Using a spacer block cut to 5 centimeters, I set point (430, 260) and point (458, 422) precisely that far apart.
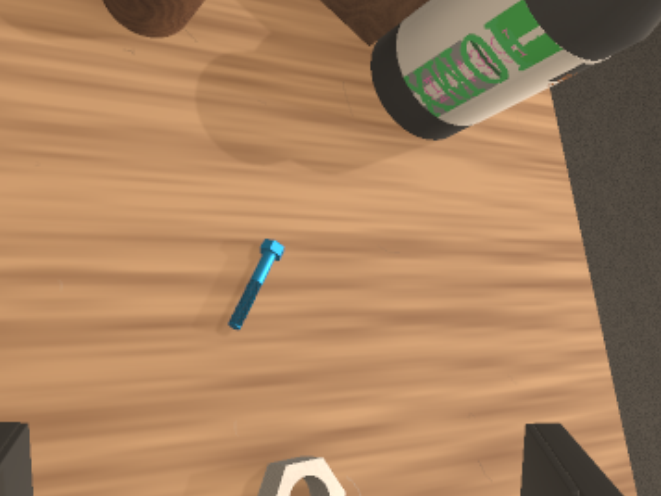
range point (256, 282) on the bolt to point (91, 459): 6 centimeters
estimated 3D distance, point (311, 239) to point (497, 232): 8 centimeters
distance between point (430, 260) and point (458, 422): 5 centimeters
